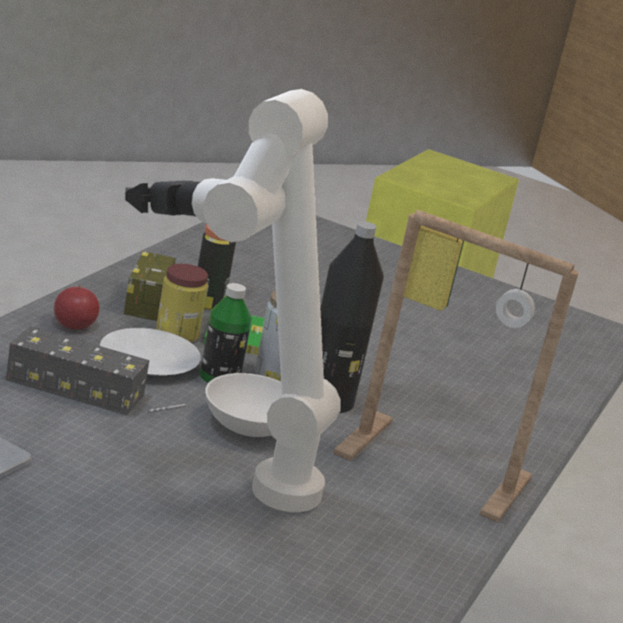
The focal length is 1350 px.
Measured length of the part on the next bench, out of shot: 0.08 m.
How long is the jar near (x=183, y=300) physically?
0.12 m.
